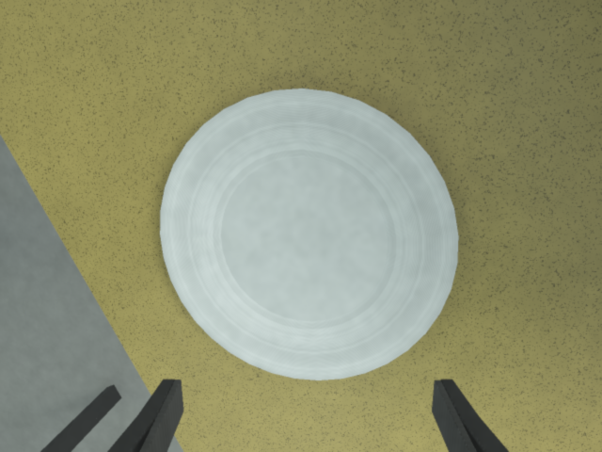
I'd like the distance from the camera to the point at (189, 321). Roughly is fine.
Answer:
0.44 metres
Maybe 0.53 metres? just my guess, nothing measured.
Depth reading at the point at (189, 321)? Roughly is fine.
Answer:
0.44 metres
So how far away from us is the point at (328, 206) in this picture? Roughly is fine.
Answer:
0.37 metres
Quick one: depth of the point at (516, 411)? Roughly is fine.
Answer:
0.39 metres
